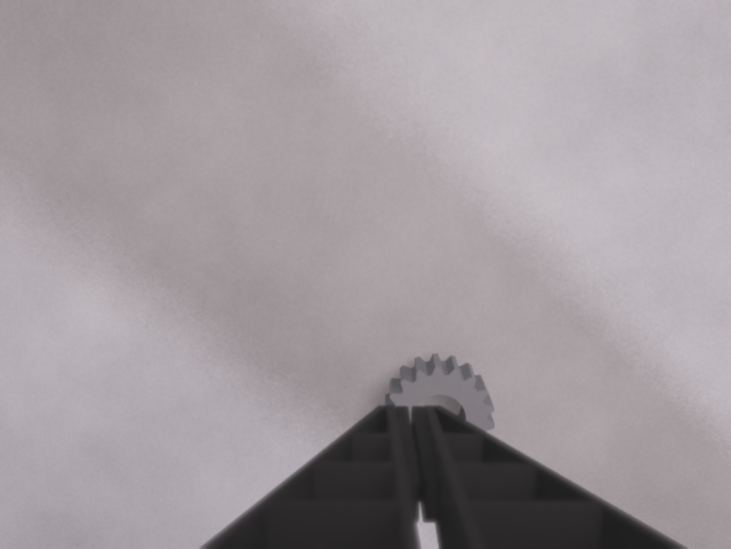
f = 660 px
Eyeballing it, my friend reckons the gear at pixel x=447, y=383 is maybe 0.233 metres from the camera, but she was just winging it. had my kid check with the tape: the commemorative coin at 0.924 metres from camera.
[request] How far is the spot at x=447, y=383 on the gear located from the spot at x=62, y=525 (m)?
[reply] 0.129 metres.
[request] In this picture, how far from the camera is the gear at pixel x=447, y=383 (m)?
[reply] 0.18 metres.
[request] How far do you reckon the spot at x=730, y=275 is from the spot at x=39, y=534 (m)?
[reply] 0.22 metres.
